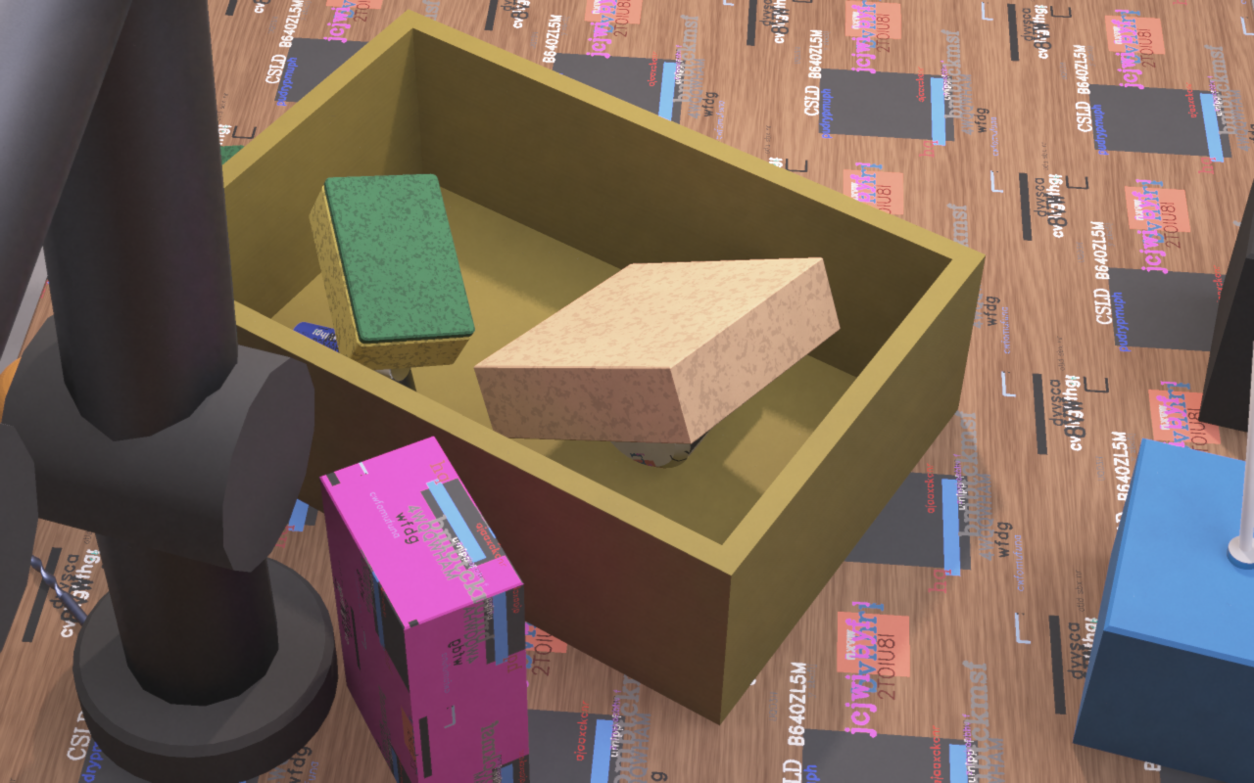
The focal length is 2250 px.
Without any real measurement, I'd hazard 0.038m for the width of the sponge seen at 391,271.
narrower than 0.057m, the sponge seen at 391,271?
No
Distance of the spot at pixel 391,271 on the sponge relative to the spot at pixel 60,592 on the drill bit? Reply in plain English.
approx 0.24m
